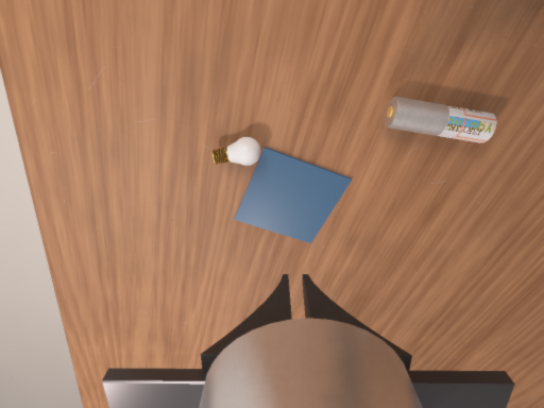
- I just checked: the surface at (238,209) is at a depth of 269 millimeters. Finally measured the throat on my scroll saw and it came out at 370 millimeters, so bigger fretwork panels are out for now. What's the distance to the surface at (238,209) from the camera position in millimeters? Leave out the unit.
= 269
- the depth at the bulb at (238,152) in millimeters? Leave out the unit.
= 222
